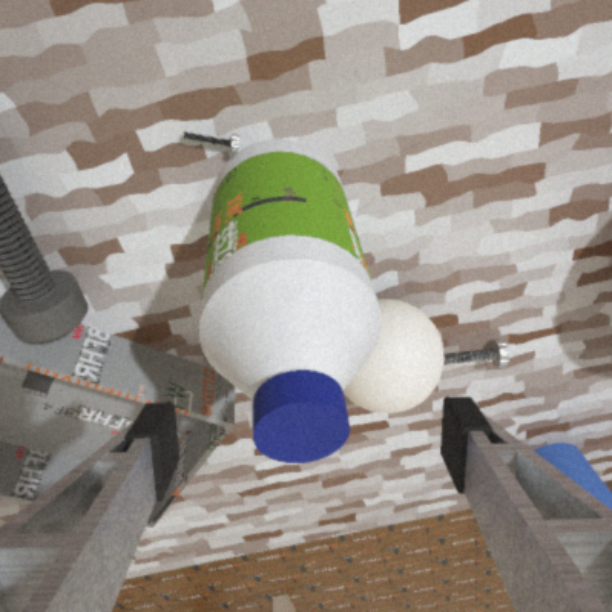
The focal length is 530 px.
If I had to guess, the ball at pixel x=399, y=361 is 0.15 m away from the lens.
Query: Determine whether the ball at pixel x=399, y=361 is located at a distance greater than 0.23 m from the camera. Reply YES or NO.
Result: YES
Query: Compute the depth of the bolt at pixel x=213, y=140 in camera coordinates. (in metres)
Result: Depth: 0.249 m.
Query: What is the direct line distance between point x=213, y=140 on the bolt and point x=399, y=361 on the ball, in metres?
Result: About 0.145 m apart.
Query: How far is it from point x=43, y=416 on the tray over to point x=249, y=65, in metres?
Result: They're about 0.268 m apart.
